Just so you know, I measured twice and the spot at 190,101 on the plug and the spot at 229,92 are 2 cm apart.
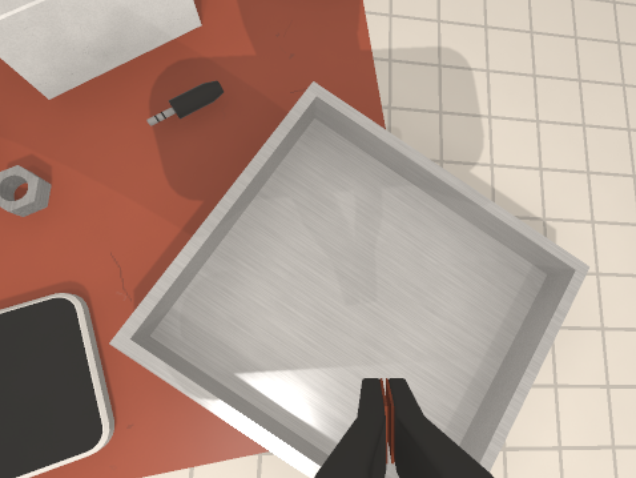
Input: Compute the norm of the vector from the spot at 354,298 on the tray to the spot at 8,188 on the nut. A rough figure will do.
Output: 15 cm
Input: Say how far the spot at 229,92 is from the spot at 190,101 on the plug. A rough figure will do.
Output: 2 cm
